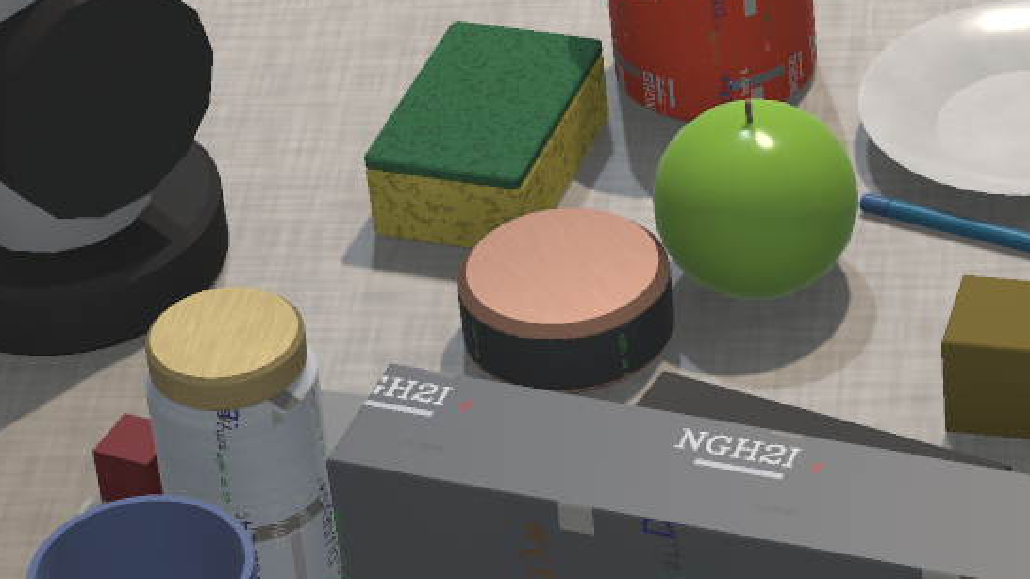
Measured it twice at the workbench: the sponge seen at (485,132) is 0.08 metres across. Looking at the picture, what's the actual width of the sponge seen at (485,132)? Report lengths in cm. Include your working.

Real size ≈ 8.0 cm (as stated)
So the width is 8.0 cm.
